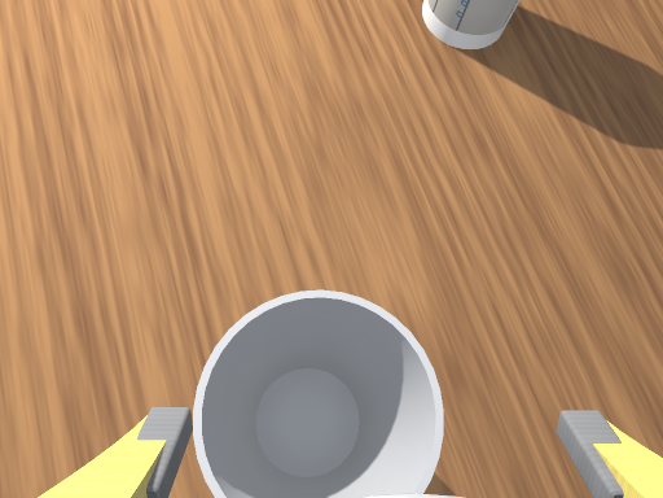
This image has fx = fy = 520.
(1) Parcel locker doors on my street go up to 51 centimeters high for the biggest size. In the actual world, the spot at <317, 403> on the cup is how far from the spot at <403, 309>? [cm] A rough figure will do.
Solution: They're about 8 centimeters apart.
